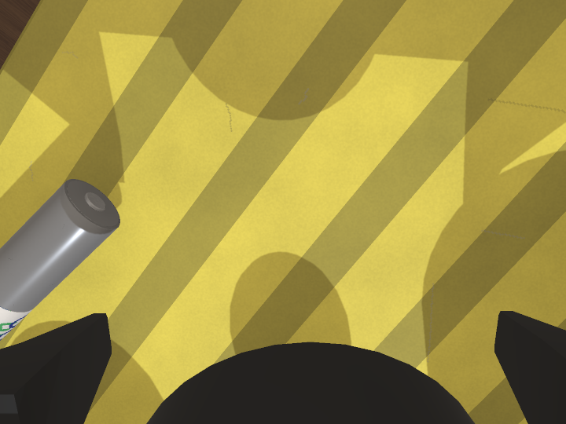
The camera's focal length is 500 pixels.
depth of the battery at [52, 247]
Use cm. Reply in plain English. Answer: 15 cm from the camera.
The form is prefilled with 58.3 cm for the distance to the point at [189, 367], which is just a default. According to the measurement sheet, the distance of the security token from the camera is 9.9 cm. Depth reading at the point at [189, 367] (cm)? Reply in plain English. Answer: Depth: 17.6 cm.
